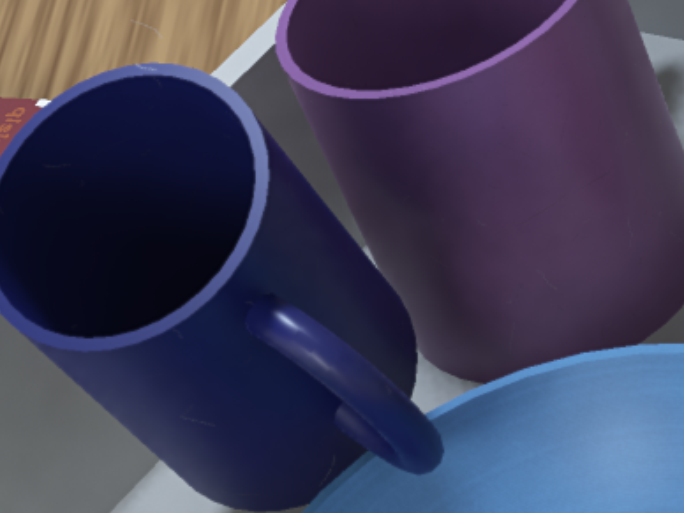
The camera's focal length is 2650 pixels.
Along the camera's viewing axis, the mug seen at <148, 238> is 63.5 cm out.
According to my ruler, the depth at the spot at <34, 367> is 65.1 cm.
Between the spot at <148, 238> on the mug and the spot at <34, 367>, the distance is 5.7 cm.
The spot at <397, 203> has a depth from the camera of 62.9 cm.
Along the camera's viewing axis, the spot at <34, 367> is 65.1 cm out.
